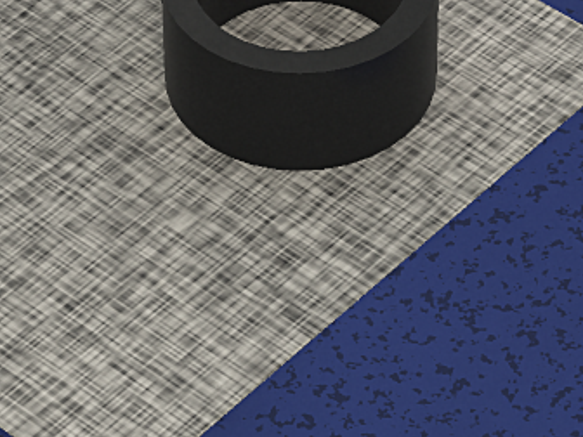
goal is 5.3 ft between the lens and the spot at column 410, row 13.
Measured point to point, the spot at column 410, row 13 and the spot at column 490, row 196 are 4.3 ft apart.
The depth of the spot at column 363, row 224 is 4.6 ft.
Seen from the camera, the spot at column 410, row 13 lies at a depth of 4.7 ft.
